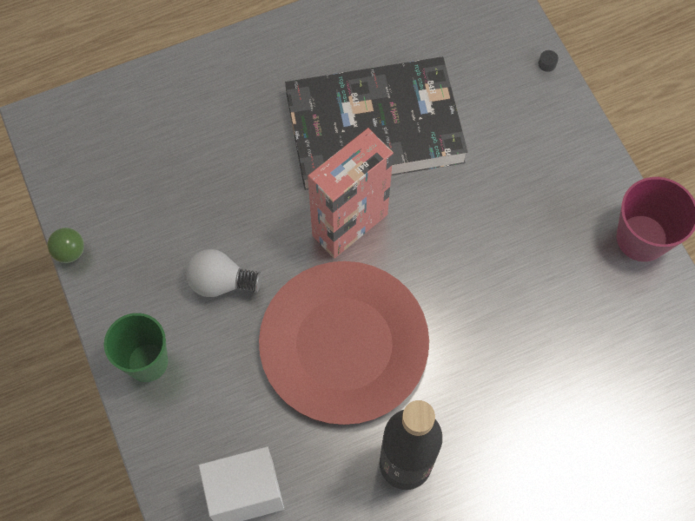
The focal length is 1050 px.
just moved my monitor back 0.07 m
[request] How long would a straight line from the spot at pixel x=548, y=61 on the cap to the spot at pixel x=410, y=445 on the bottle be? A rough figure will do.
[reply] about 0.59 m
